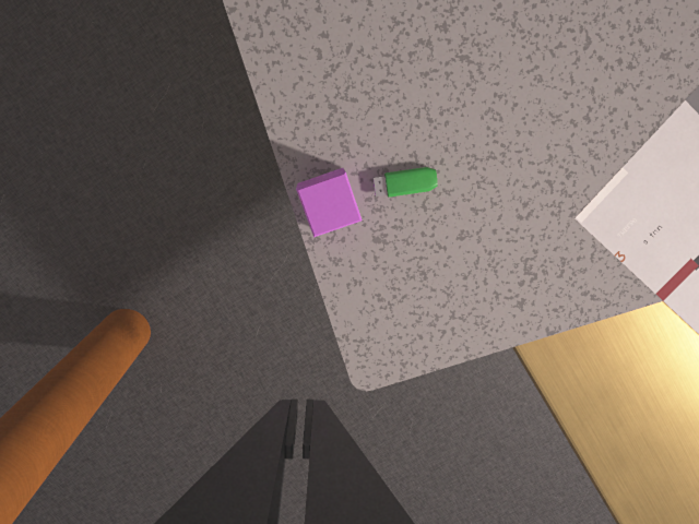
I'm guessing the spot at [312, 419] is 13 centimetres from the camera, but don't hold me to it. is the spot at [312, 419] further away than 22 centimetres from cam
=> No
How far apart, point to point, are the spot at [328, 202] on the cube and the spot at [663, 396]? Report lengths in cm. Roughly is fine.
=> The distance from the spot at [328, 202] on the cube to the spot at [663, 396] is 34 centimetres.
